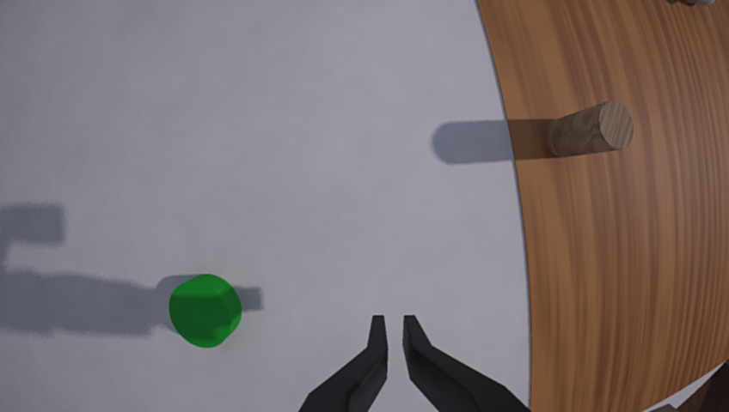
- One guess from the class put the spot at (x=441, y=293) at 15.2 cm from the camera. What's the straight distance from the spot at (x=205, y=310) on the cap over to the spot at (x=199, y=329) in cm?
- 1.3 cm.
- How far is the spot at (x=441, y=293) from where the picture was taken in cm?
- 17.4 cm.
